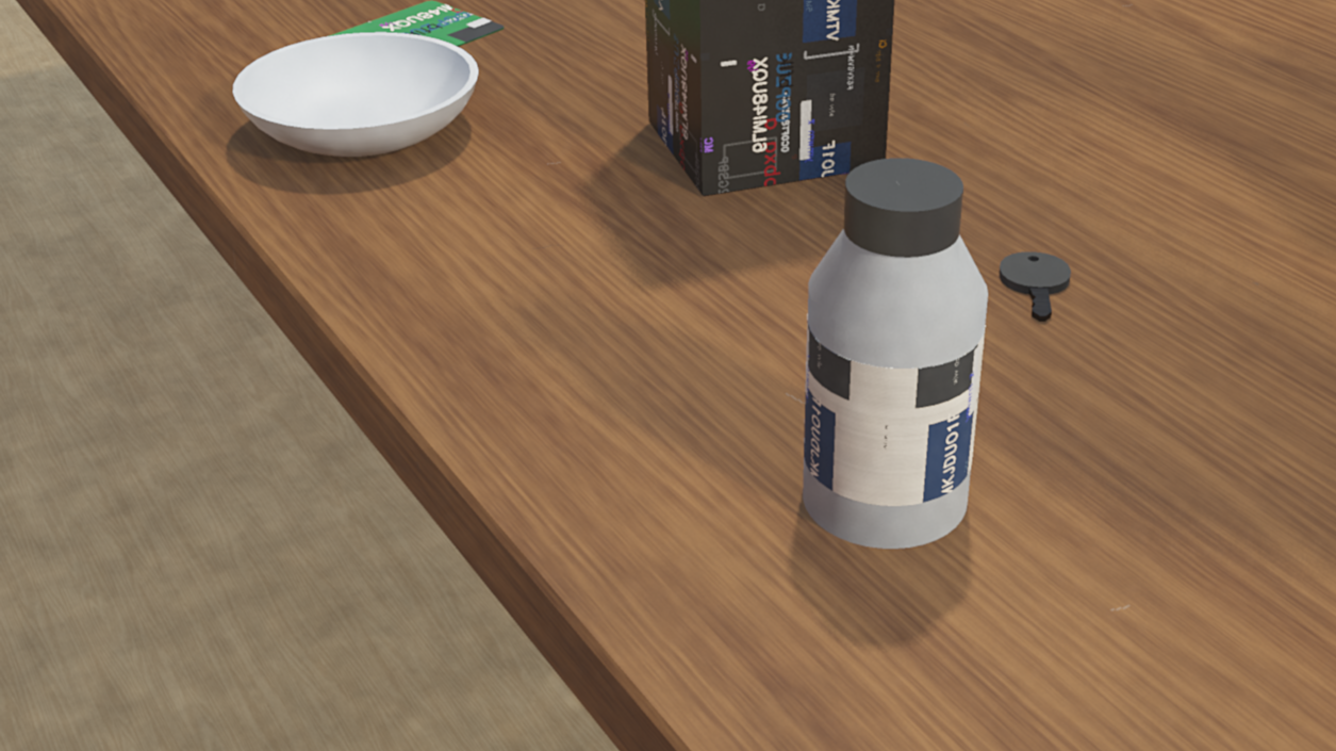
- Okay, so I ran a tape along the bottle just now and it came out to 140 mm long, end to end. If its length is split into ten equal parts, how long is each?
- 14 mm
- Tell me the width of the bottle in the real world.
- approx. 60 mm
